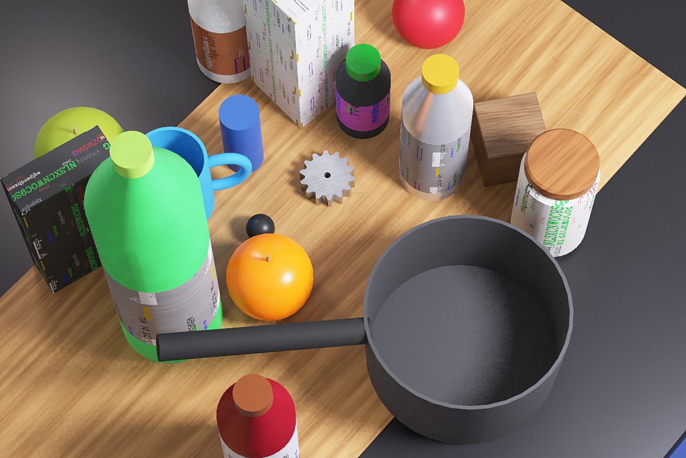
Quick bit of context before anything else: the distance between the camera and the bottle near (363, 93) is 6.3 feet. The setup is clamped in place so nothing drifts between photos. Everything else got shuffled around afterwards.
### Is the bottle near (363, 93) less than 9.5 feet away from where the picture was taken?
Yes

